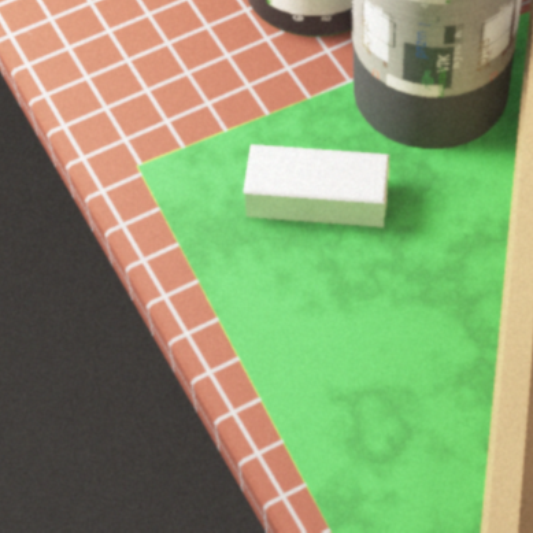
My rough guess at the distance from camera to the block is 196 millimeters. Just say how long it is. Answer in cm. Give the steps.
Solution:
Depth ~ 72.3 cm
Opposite edges: (246, 180), (386, 191)
Apparent size = sqrt((386 - 246)**2 + (191 - 180)**2) = 140 px
Focal length ~ 1600 px
Physical size = depth * apparent size / focal length = 72.3 * 140 / 1600 = 6.3 cm
